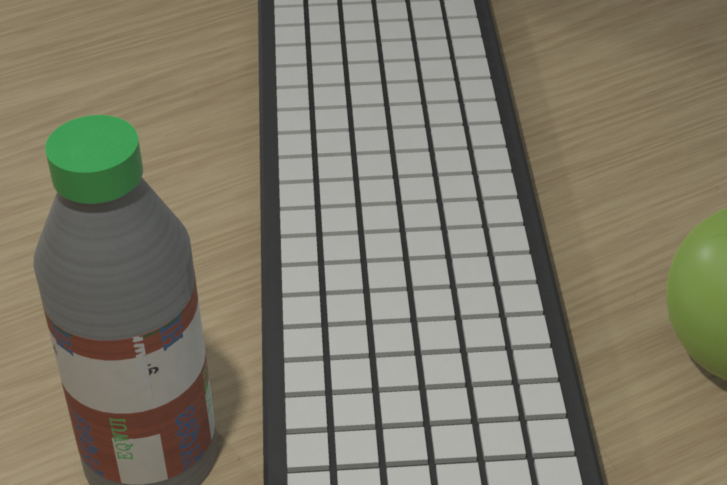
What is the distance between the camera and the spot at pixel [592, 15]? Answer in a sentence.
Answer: I'd say 0.78 m.
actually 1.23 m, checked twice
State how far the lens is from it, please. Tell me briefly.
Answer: 1.23 m, as you mentioned.
